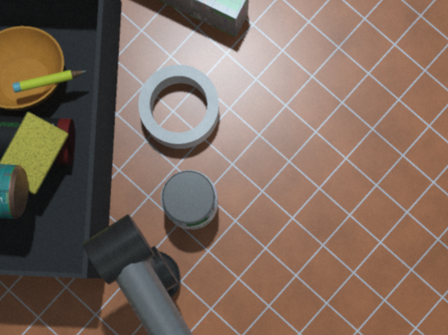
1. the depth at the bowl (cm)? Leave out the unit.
130
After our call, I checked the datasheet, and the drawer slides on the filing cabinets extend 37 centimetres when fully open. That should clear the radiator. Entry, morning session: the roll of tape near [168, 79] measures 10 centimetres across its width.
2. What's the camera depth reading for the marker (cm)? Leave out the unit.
117
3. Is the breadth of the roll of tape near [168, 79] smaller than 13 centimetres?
yes
